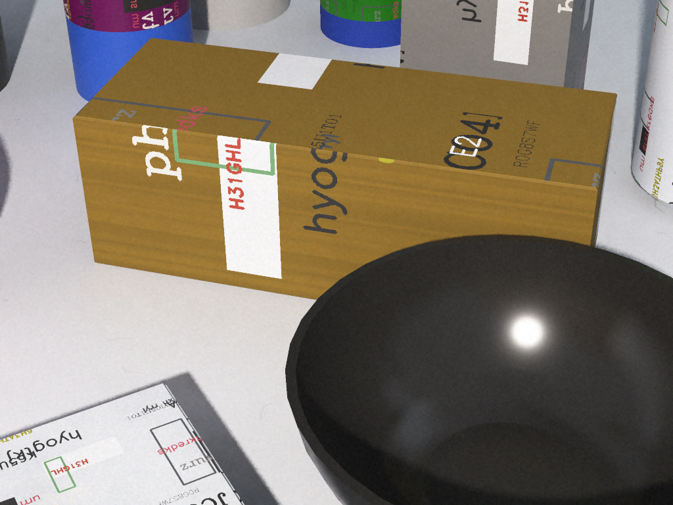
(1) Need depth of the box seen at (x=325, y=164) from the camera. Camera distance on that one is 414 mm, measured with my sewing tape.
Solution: 414 mm
